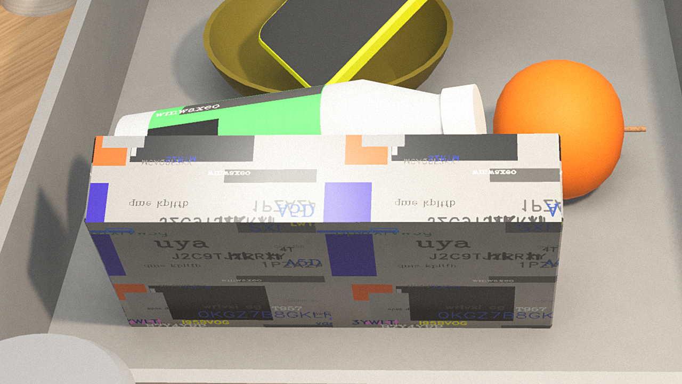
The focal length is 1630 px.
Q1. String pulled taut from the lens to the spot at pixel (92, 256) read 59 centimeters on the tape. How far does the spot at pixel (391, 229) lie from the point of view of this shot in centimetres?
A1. 49

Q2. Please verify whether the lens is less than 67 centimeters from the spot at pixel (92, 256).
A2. Yep

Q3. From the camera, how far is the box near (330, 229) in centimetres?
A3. 49

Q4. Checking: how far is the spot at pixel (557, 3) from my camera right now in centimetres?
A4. 72

